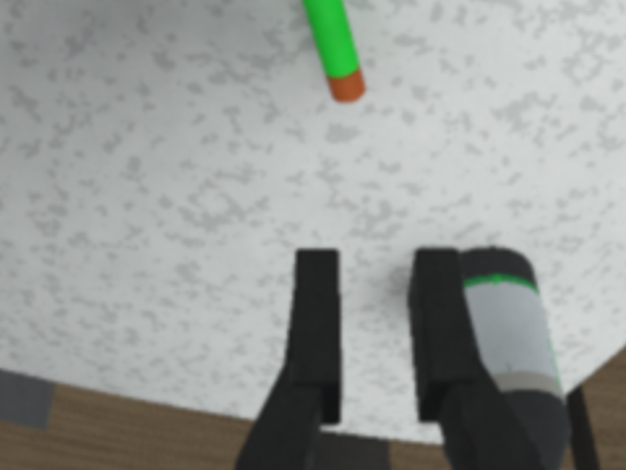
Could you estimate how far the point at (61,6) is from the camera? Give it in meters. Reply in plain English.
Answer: Roughly 0.188 meters.
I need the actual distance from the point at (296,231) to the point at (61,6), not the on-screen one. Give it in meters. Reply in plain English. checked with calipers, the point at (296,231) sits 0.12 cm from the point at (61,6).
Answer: 0.12 cm can't be right. It looks like about 0.122 meters.
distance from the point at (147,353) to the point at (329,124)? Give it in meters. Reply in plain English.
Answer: I'd say 0.17 meters.
